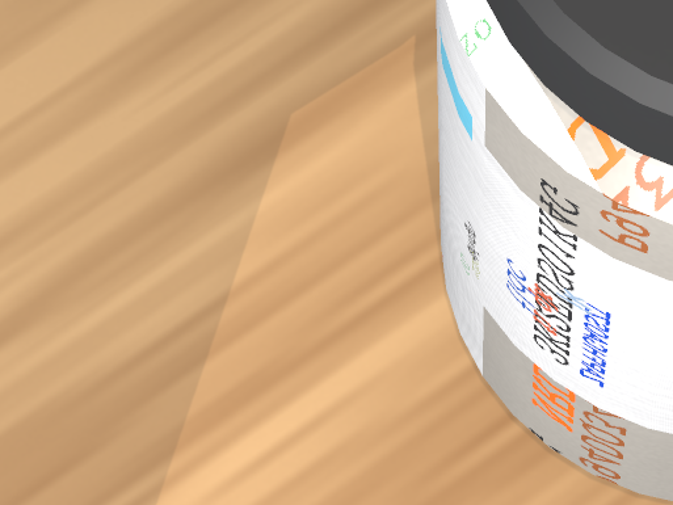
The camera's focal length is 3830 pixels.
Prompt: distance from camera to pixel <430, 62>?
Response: approximately 45.5 cm

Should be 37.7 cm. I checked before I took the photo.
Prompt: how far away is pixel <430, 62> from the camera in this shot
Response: 37.7 cm

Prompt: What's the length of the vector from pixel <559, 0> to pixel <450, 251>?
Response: approximately 7.1 cm

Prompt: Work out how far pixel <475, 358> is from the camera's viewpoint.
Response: approximately 35.9 cm

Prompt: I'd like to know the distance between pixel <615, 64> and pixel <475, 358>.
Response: approximately 8.4 cm

